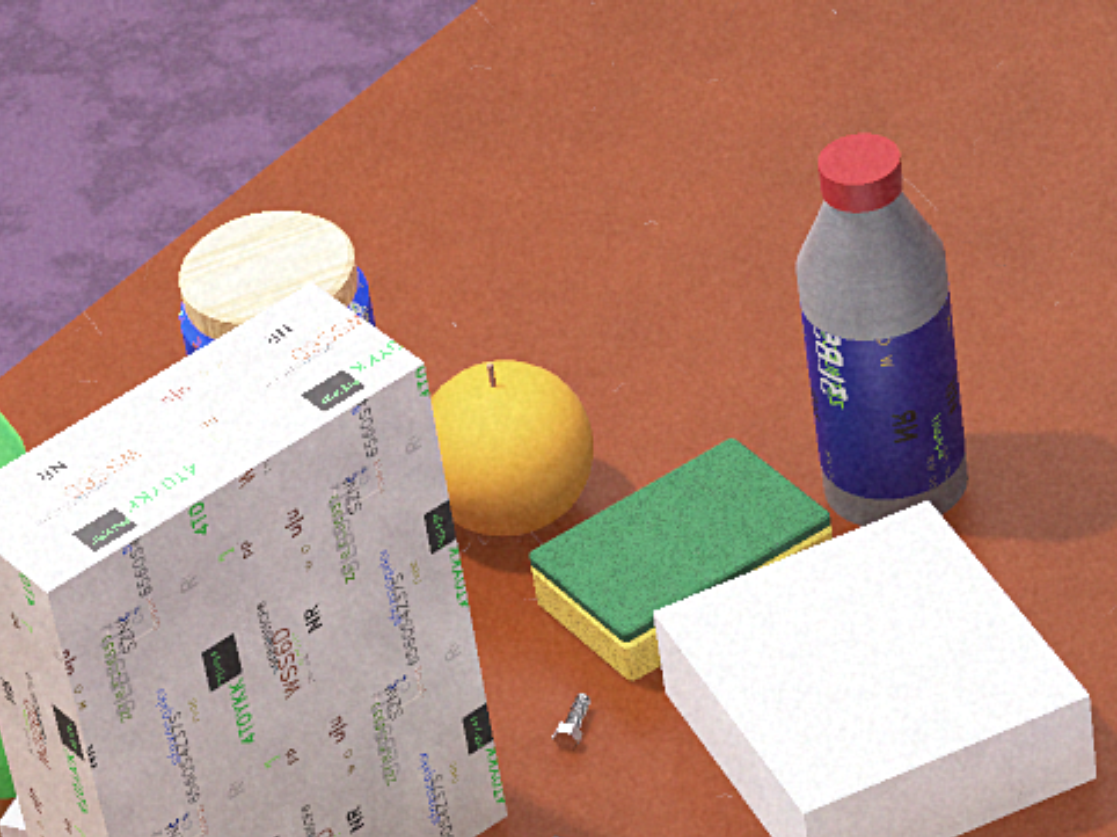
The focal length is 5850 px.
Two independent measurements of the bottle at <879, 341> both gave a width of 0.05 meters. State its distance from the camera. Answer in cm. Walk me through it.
True span ~ 5.0 cm (your figure)
Endpoints: (804, 337), (951, 318)
Span in the image = sqrt((951 - 804)**2 + (337 - 318)**2) = 148 px
Depth = focal length * true span / span in the image = 5850 * 5.0 / 148 = 197.6 cm
